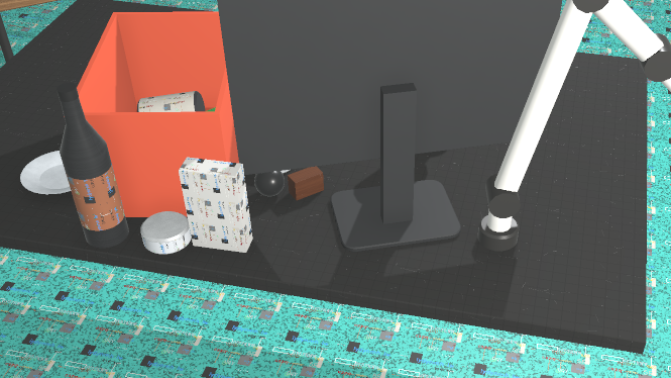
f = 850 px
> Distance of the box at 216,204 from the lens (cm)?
I'd say 144 centimeters.
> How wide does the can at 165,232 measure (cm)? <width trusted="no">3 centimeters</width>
roughly 8 centimeters
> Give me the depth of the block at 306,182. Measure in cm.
160 centimeters from the camera.
